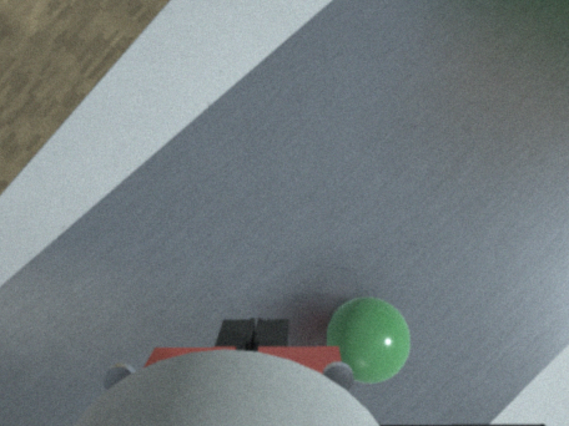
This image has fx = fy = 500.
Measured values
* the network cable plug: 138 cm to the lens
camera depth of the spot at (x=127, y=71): 30.2 cm
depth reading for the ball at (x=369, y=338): 22.7 cm
